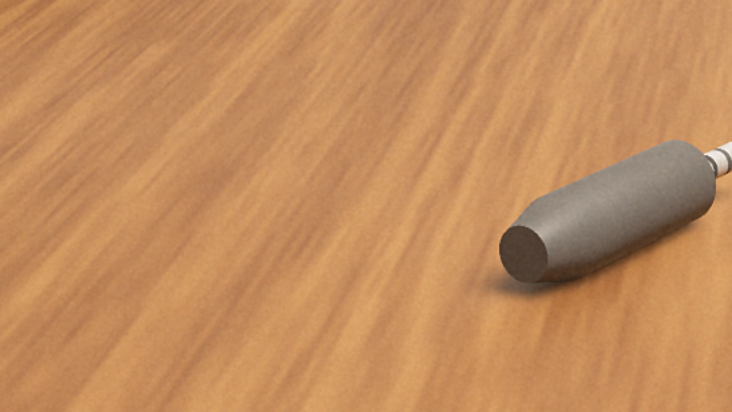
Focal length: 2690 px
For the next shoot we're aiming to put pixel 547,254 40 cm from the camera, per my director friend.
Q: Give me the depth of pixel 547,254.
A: 30 cm
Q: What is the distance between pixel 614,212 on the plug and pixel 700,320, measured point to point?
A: 2 cm
